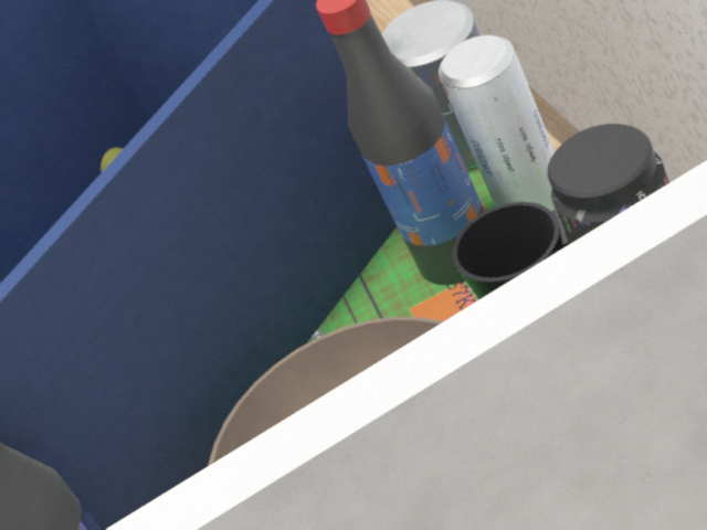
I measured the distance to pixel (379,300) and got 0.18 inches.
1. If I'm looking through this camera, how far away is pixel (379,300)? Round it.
That 0.18 inches doesn't fit this picture. I'd estimate 46 inches.
